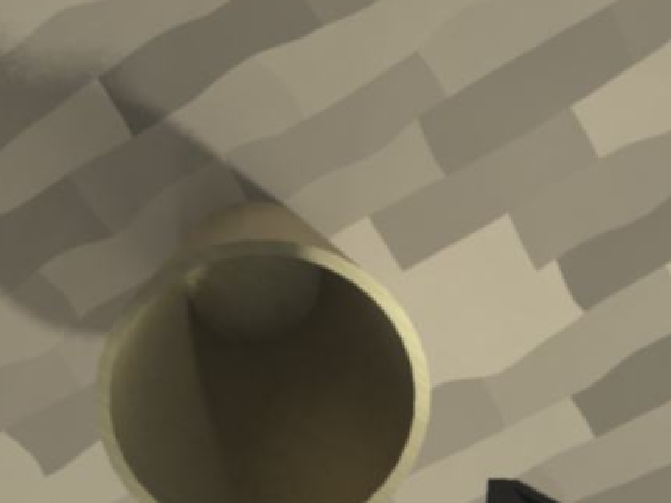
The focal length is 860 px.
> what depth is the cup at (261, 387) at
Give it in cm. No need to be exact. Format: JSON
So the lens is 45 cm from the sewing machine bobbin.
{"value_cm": 25}
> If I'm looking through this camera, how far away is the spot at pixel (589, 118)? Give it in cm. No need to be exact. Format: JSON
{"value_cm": 27}
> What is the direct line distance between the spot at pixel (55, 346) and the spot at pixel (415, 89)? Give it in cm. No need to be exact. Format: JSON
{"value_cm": 14}
